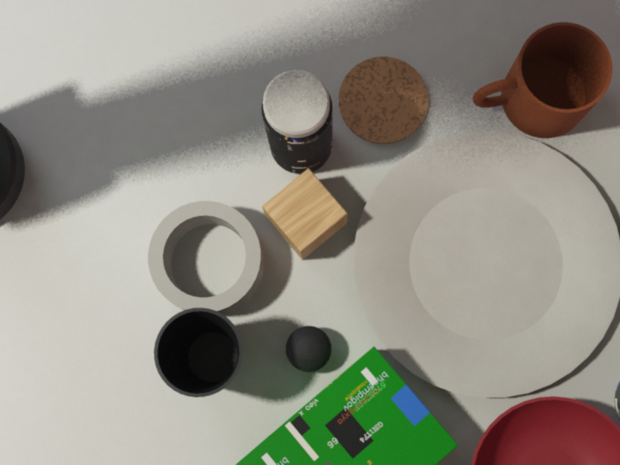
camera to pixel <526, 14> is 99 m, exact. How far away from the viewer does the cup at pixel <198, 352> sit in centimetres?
94.2 cm
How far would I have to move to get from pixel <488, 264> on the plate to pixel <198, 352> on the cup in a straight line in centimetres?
28.8 cm
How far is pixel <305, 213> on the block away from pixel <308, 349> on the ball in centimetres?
12.3 cm
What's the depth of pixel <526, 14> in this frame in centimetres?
About 99.4 cm, going by the photo. Is 99 m a typo?
